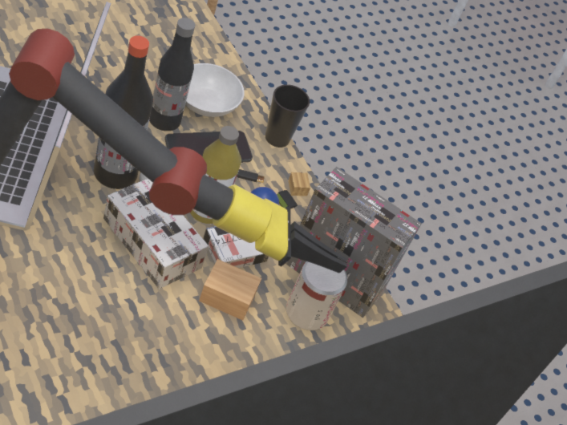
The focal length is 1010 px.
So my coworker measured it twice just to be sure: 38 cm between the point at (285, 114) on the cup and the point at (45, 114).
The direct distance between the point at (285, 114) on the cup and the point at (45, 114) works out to 38 cm.
